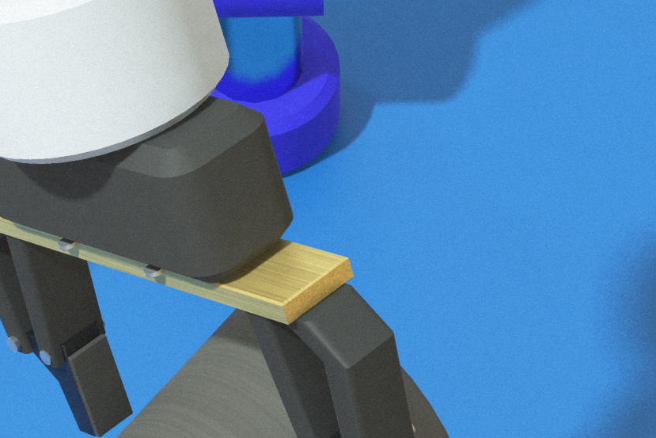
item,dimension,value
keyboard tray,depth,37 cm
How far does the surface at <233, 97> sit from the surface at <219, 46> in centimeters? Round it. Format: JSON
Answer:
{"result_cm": 41}
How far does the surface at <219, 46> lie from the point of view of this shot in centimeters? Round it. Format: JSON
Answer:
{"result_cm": 59}
